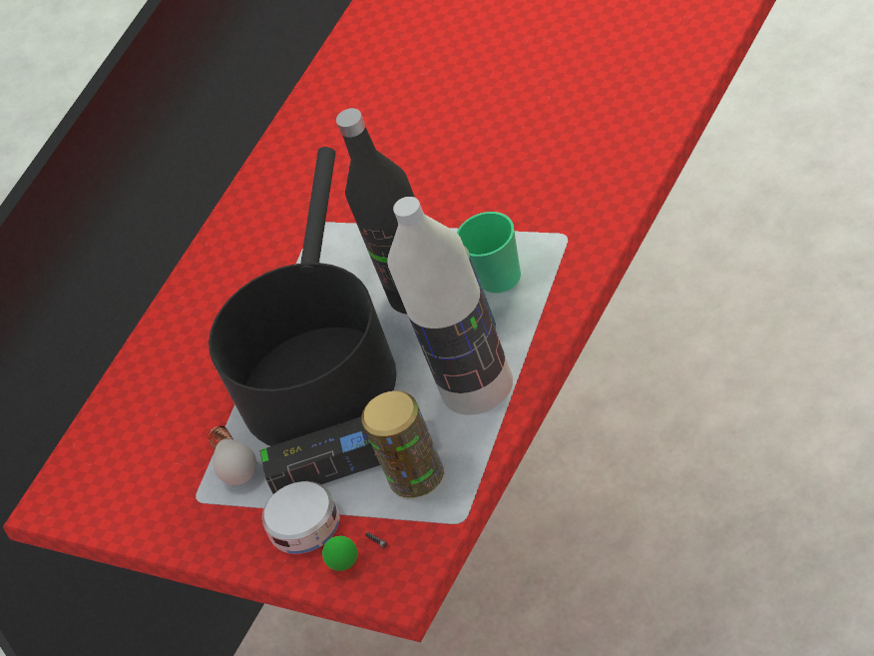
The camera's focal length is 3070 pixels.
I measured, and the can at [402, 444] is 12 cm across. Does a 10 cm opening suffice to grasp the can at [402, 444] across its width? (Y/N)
N.
